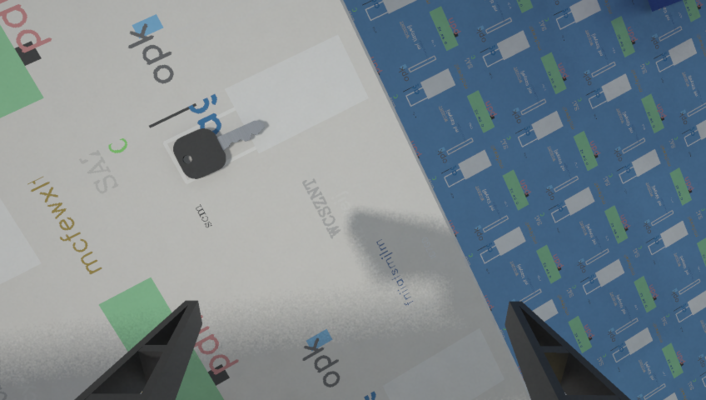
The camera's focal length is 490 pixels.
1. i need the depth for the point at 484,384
26.1 centimetres
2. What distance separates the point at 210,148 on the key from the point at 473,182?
96.5 centimetres
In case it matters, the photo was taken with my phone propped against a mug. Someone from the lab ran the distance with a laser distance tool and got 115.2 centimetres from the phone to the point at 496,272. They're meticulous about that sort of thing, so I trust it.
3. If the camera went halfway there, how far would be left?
57.6 centimetres
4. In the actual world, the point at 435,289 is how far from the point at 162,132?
15.3 centimetres
